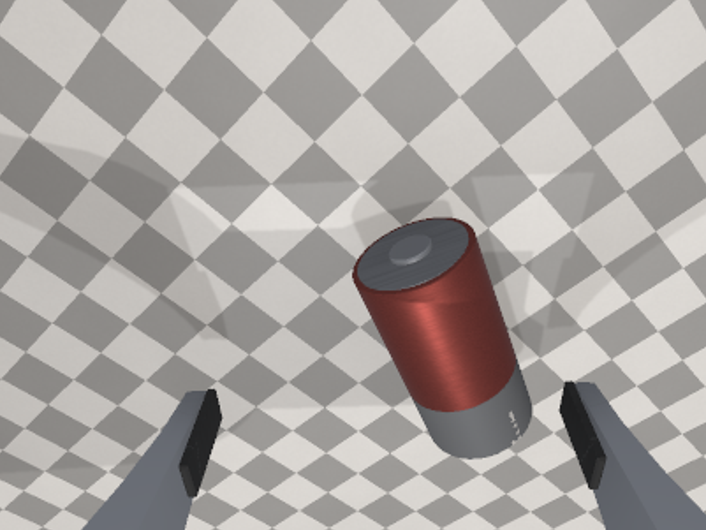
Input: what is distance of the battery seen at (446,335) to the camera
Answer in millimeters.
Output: around 106 mm
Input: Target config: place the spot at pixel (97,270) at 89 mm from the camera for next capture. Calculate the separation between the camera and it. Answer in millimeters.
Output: around 131 mm
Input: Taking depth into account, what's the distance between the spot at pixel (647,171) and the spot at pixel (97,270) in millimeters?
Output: around 122 mm
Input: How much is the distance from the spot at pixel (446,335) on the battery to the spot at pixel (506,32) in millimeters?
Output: around 56 mm
